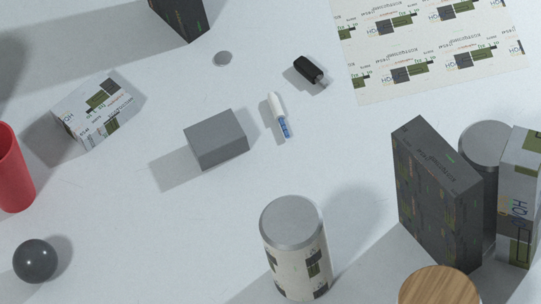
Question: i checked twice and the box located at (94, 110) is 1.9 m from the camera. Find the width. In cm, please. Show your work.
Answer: Distance from the camera ≈ 190.0 cm, as given
Edge pixels: (67, 132), (122, 88)
Size in the image = √((122 - 67)² + (132 - 88)²) = 70 px
Focal length ≈ 1170 px
True size = distance from the camera × size in the image / focal length = 190.0 × 70 / 1170 = 11.4 cm
